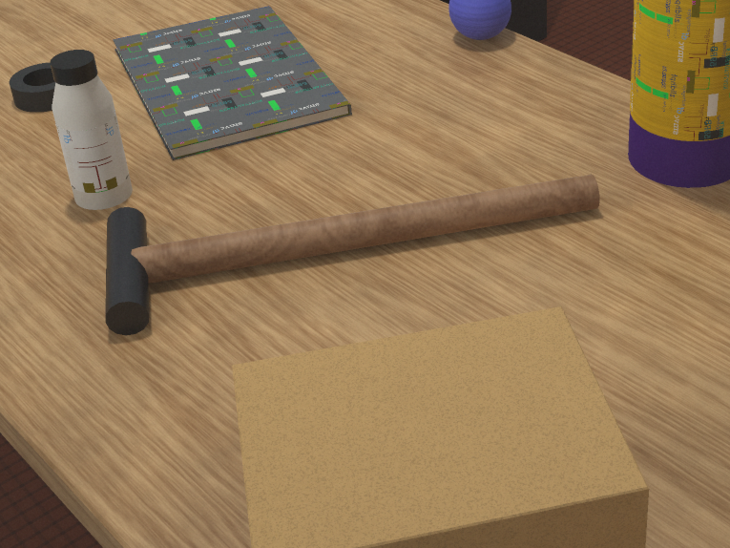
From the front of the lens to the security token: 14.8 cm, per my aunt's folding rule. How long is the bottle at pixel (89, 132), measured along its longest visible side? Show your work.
Depth ≈ 88.0 cm
Endpoints: (70, 51), (106, 207)
Apparent size = √((106 - 70)² + (207 - 51)²) = 160 px
Focal length ≈ 1230 px
True size = depth · apparent size / focal length = 88.0 · 160 / 1230 = 11.4 cm
